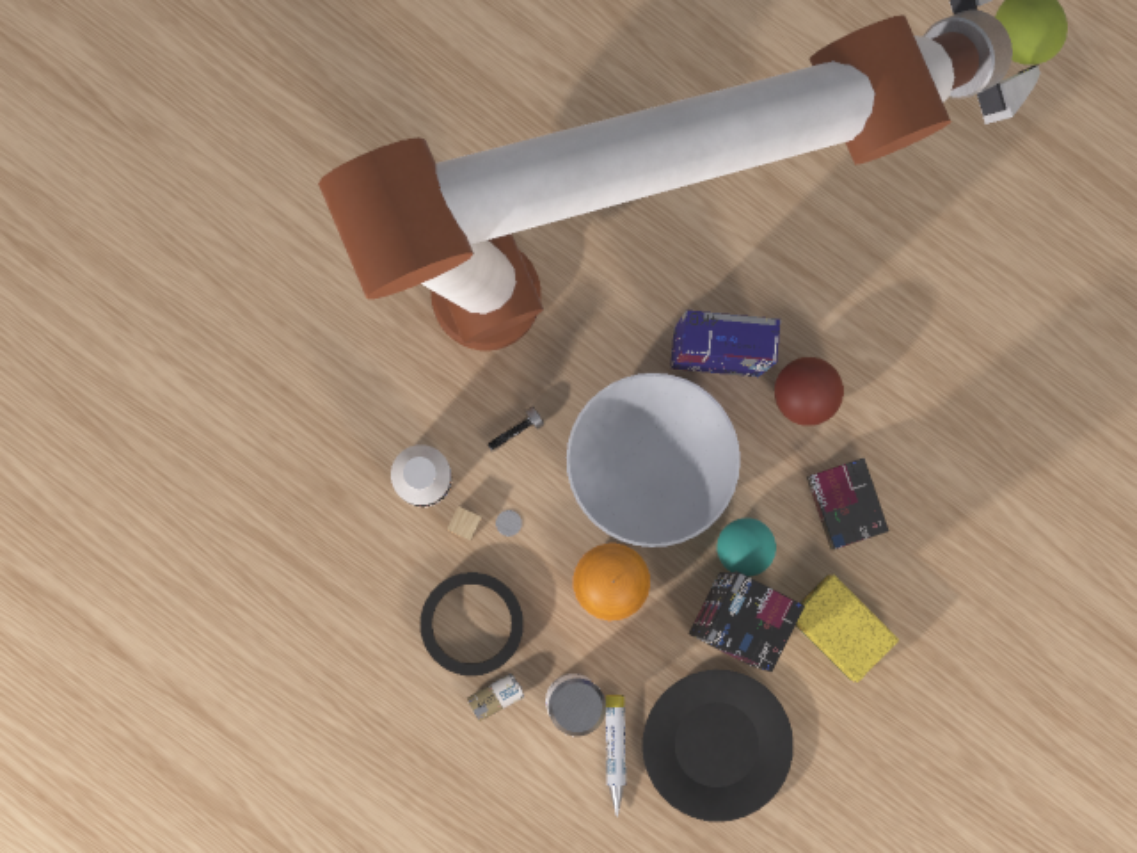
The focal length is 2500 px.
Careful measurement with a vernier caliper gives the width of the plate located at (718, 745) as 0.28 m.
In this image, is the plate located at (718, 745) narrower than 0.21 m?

No

